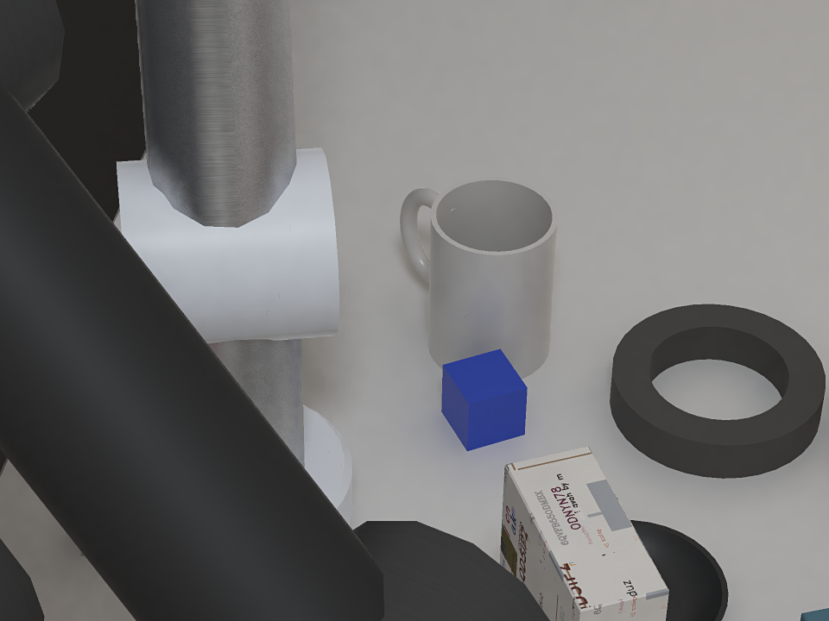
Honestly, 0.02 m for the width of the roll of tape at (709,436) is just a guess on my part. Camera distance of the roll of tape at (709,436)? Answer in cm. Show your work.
Physical size: about 11.3 cm
Endpoints: (611, 379), (822, 402)
Apparent size = sqrt((822 - 611)^2 + (402 - 379)^2) = 212 px
Focal length: about 2430 px
Distance from the camera = focal length * physical size / apparent size = 2430 * 11.3 / 212 = 129.5 cm
